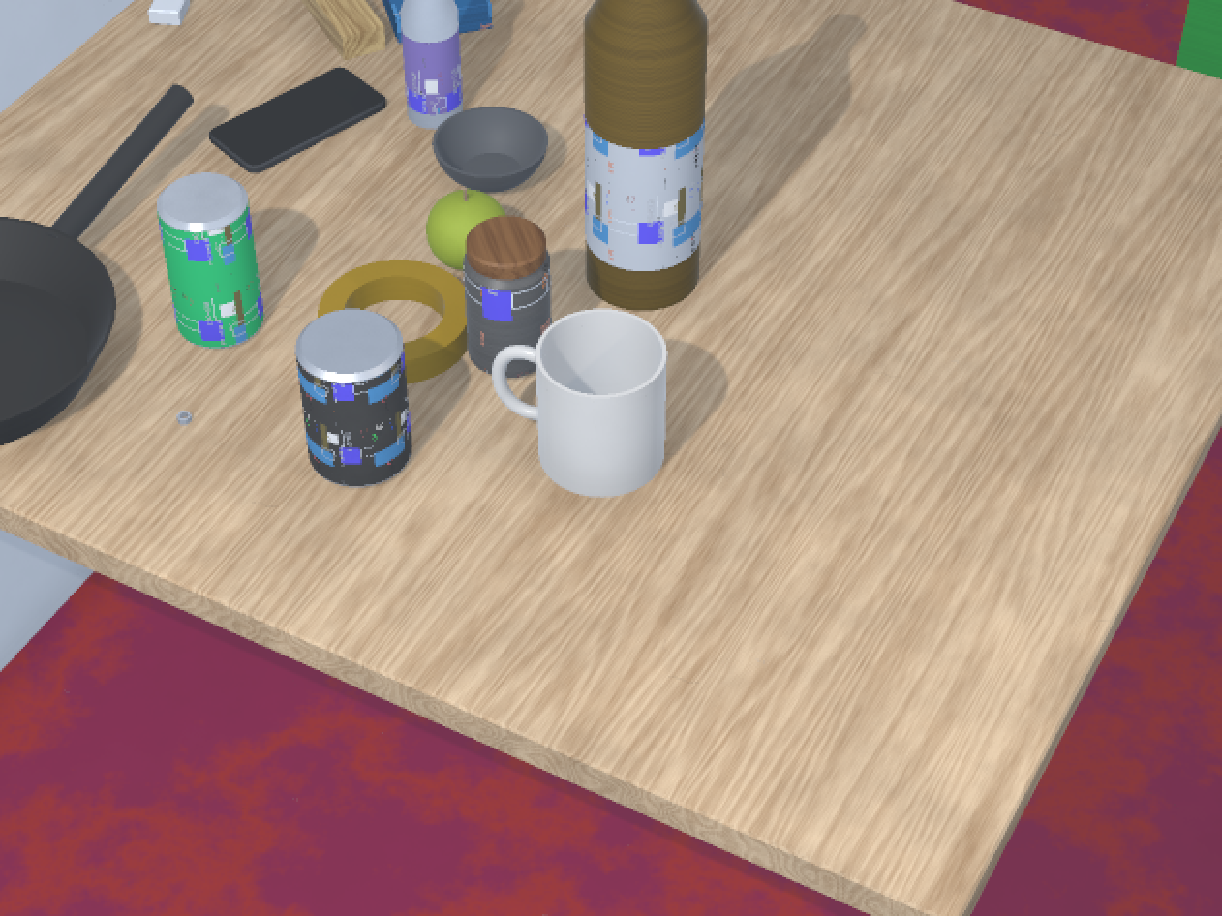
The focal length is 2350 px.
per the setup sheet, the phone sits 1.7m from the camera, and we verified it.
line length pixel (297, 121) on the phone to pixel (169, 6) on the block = 0.17m.
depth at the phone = 1.7m.
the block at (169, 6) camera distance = 1.79m.
